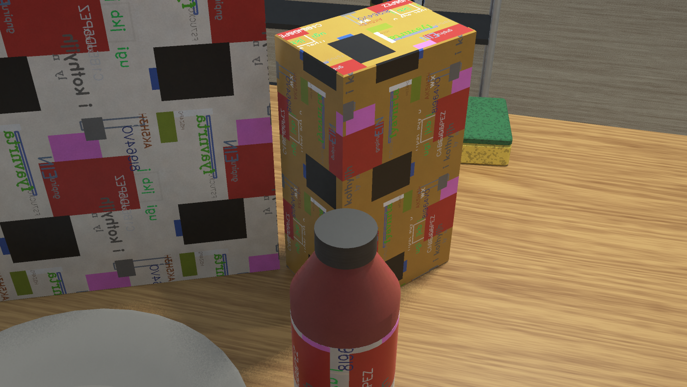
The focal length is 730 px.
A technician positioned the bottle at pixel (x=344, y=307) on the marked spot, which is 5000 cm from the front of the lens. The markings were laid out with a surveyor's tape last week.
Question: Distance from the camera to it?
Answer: Roughly 34.4 cm. The 5000 cm figure must have the wrong number or unit.

